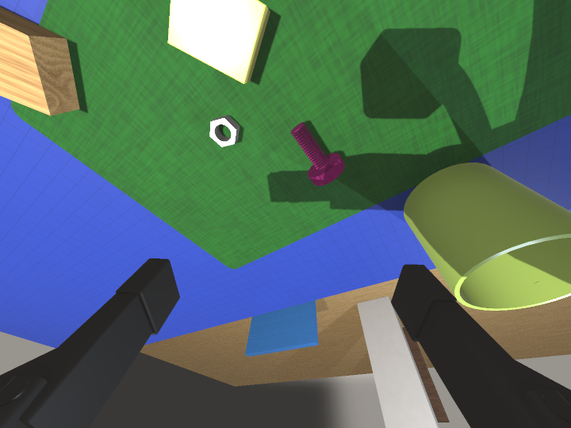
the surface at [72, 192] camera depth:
21 centimeters.
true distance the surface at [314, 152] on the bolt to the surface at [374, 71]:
6 centimeters.
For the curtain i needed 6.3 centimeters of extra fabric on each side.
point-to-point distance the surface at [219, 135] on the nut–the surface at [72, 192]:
18 centimeters.
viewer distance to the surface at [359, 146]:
16 centimeters.
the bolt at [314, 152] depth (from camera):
15 centimeters.
